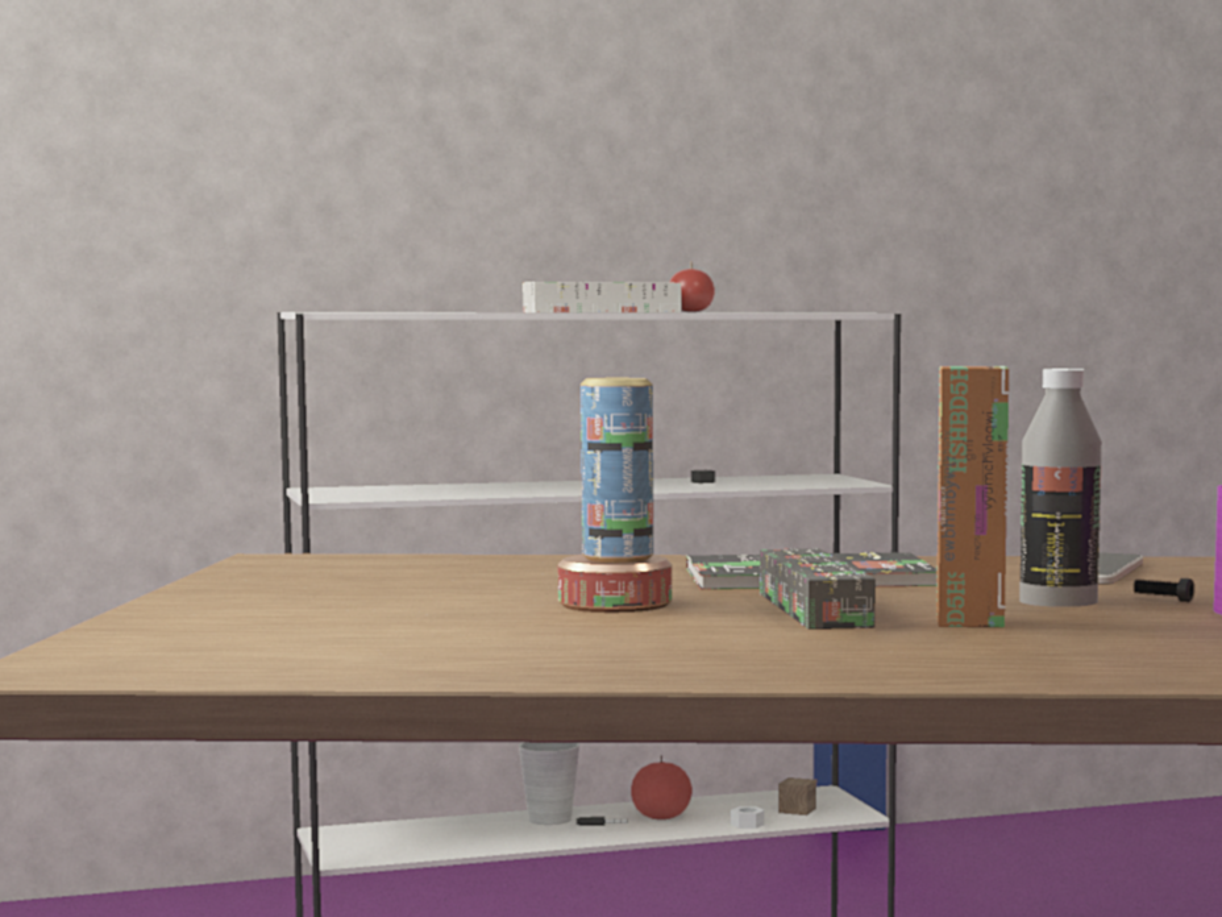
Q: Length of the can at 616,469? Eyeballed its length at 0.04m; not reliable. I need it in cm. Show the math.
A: Depth ≈ 148.3 cm
Edges: (616, 378), (618, 561)
Span in the image = √((618 − 616)² + (561 − 378)²) = 183 px
Focal length ≈ 2030 px
Real span = depth × span in the image ÷ focal length = 148.3 × 183 ÷ 2030 = 13.4 cm
